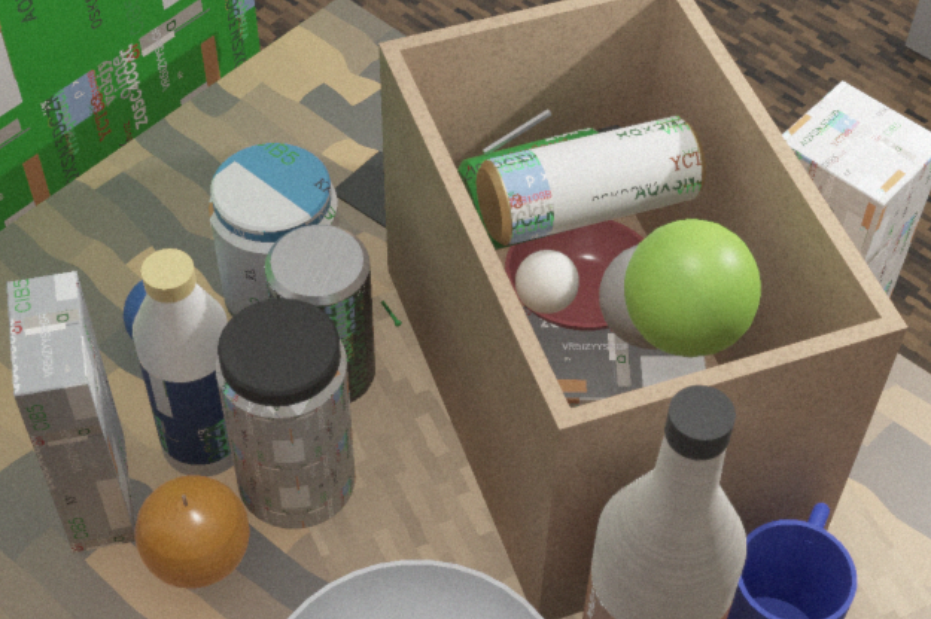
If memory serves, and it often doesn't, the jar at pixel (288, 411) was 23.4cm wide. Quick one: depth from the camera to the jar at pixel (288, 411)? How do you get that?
Real size ≈ 7.2 cm
Edges: (225, 418), (349, 408)
Size in the image = √((349 − 225)² + (418 − 408)²) = 124 px
Focal length ≈ 1570 px
Depth = focal length × real size ÷ size in the image = 1570 × 7.2 ÷ 124 = 91.2 cm
